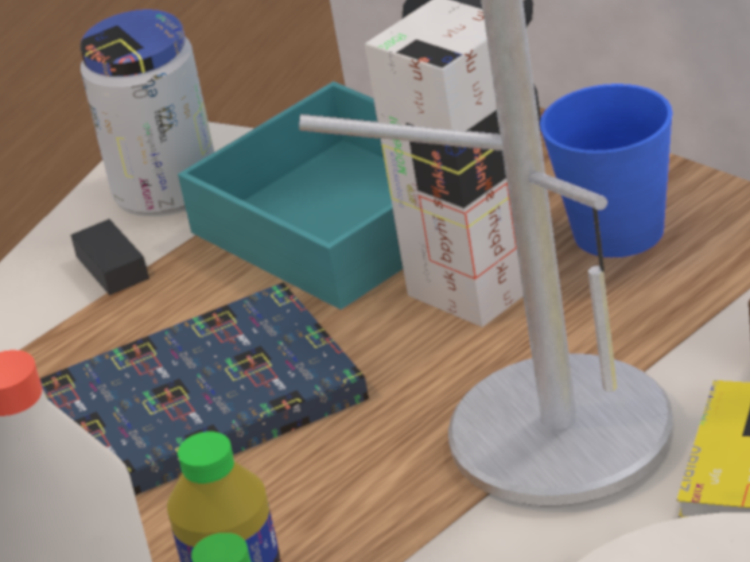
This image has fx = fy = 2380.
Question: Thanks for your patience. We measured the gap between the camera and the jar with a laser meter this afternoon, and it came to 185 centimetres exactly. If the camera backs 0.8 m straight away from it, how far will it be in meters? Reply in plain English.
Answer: It works out to 2.65 m.

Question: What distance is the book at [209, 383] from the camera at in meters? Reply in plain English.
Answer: In camera coordinates, the book at [209, 383] has a depth of 1.67 m.

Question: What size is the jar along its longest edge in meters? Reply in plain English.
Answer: The longest visible dimension of the jar is 0.16 m.

